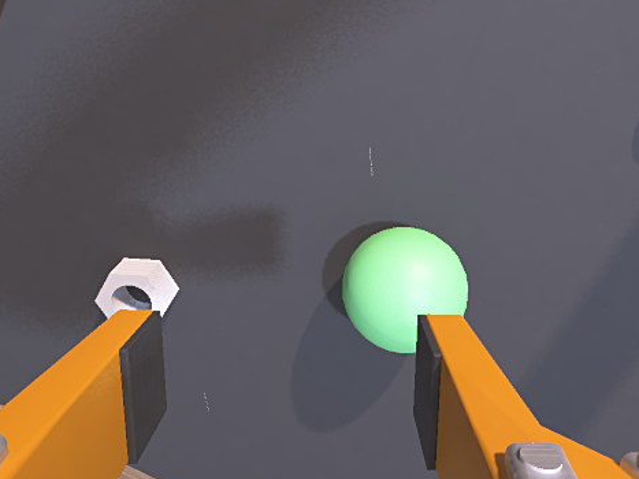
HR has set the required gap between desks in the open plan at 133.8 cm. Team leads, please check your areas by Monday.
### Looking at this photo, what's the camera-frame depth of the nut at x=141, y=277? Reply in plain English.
The depth is 29.7 cm.

